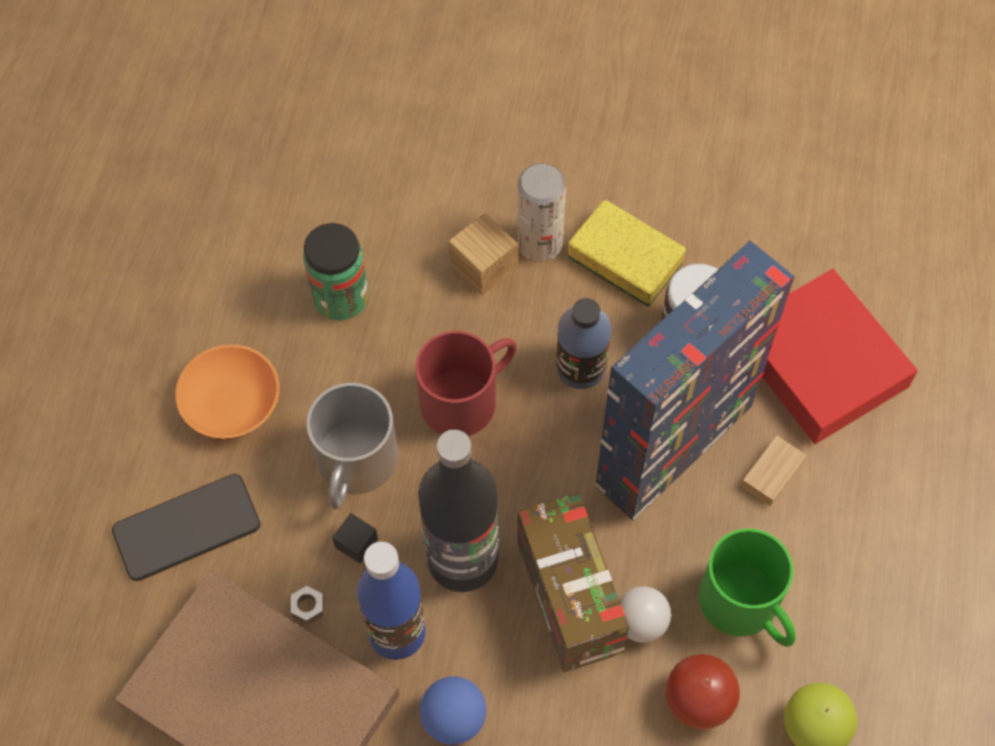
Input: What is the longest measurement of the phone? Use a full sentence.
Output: The true length of the phone, not its pixel size, is 0.15 meters.
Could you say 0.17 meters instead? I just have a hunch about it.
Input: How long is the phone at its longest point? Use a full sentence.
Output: The true length of the phone, not its pixel size, is 0.15 meters.
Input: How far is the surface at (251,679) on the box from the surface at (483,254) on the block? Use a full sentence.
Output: The segment joining the surface at (251,679) on the box and the surface at (483,254) on the block has a length of 0.53 meters.
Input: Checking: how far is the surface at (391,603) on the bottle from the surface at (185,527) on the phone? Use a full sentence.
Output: From the surface at (391,603) on the bottle to the surface at (185,527) on the phone it is 0.31 meters.
